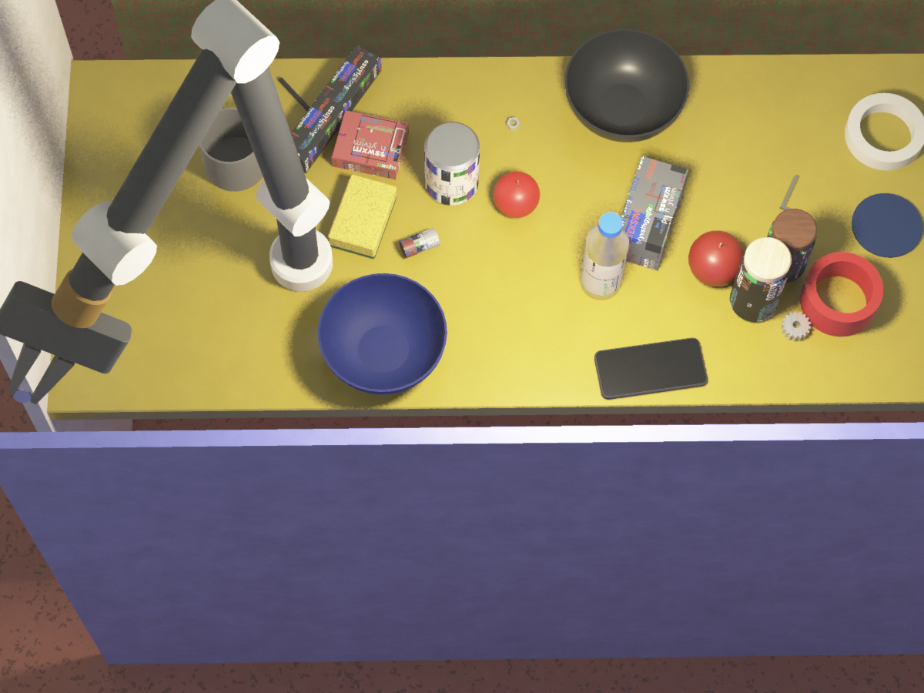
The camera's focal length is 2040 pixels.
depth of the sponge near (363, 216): 2.75 meters
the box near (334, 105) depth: 2.81 meters
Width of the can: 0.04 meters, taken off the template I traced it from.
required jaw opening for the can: 0.04 meters
